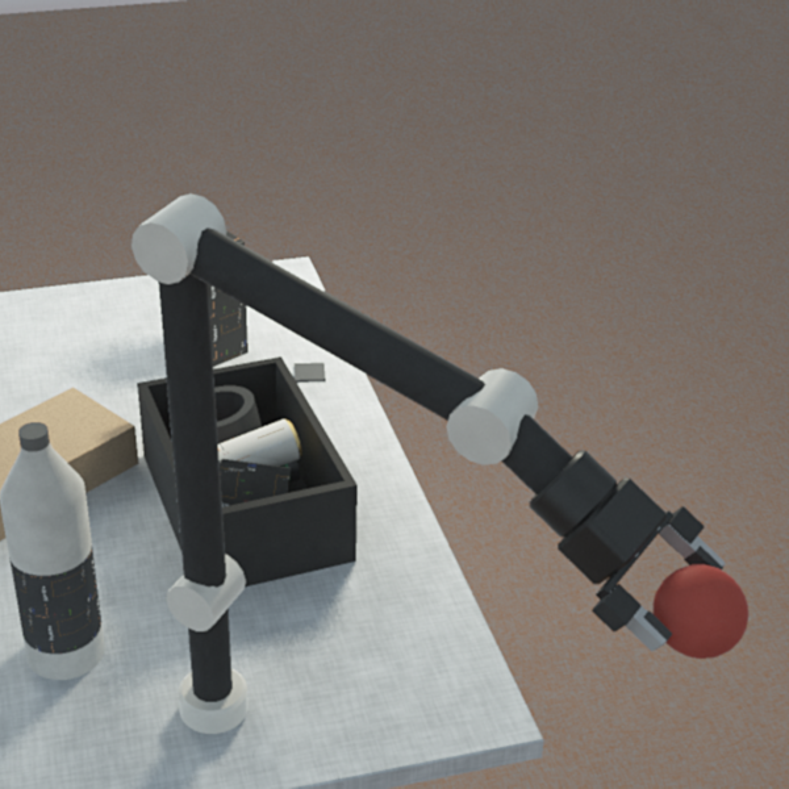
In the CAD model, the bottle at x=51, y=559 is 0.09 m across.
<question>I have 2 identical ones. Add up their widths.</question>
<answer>That comes to 0.18 m.</answer>
